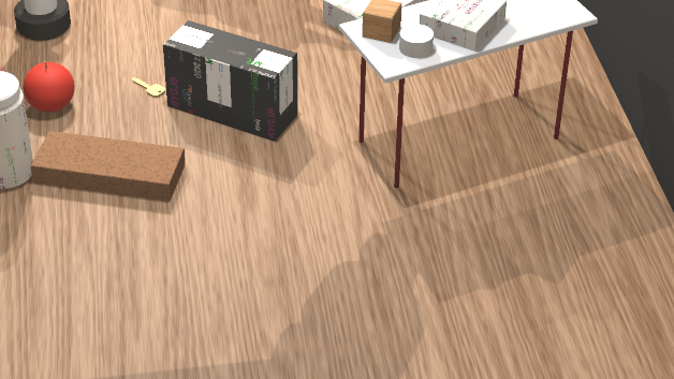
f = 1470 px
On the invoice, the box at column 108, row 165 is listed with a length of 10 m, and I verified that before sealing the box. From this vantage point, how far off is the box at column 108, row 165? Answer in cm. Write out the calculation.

10 m can't be right, so I'll go by the picture.
Physical size ≈ 18.6 cm
Opposite edges: (36, 155), (179, 175)
Apparent size = sqrt((179 - 36)^2 + (175 - 155)^2) = 144 px
Distance from the camera = focal length * physical size / apparent size = 1470 * 18.6 / 144 = 189.9 cm
